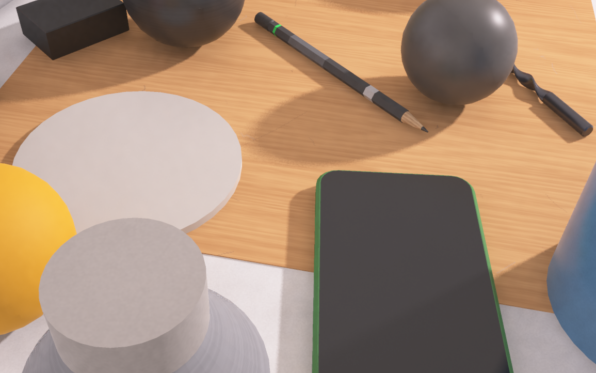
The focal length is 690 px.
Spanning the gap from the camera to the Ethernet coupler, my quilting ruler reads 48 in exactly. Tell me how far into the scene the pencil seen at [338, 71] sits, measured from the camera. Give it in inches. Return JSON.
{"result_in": 14.4}
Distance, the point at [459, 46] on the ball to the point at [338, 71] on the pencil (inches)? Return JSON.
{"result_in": 2.8}
